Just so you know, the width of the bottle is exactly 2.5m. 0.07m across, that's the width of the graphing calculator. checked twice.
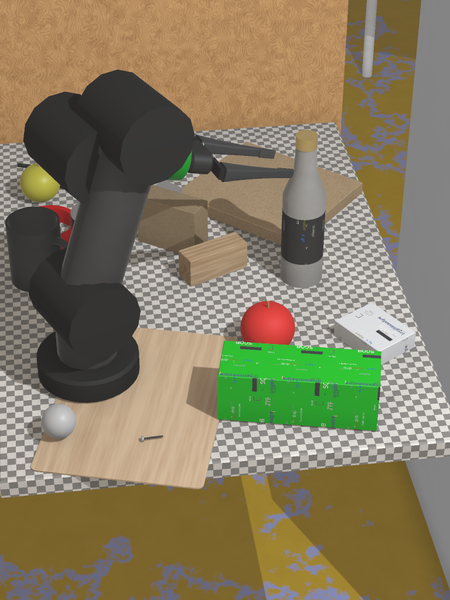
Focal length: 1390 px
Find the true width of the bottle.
2.5m can't be right. It looks like about 0.06m.

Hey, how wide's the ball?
Somewhere near 0.04m.

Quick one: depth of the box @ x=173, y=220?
Maybe 2.02m.

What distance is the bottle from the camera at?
It's about 1.91m away.

